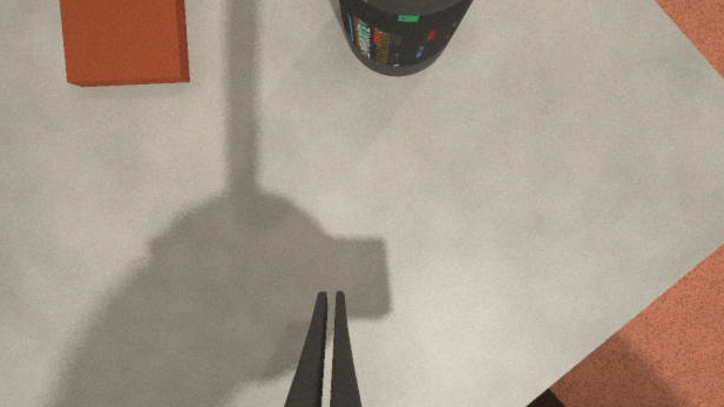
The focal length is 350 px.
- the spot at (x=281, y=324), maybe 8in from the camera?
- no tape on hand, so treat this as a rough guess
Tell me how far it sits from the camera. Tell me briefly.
Maybe 7in.

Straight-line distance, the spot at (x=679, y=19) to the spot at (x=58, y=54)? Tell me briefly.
My estimate is 54in.

